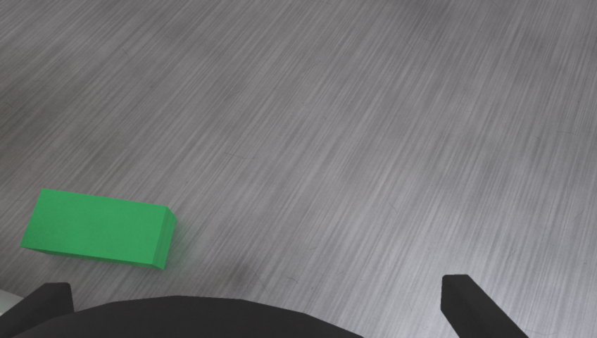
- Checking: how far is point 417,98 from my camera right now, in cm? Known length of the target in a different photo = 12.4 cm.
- It's about 20.2 centimetres away.
